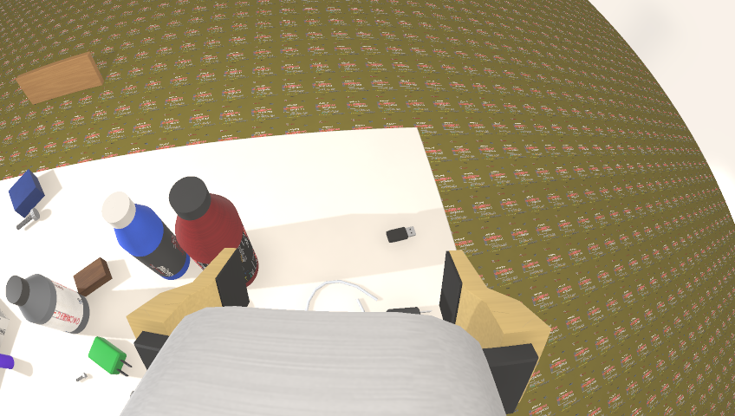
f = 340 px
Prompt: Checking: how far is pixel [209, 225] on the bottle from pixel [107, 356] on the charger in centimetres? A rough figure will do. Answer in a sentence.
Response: They're about 24 cm apart.

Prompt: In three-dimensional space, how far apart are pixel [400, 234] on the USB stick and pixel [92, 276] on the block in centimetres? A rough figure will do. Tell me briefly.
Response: Roughly 40 cm in a straight line.

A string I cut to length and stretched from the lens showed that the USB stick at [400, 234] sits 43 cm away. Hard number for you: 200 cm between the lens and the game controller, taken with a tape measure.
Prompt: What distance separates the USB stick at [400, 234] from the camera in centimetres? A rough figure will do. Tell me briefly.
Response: According to the information above, 43 cm.

